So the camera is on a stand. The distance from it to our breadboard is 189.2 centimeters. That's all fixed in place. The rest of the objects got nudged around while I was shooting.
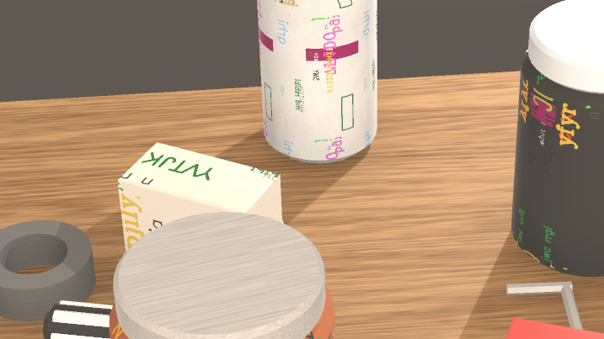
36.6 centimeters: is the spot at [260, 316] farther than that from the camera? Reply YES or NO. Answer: YES.
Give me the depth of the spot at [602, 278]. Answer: 74 centimeters.
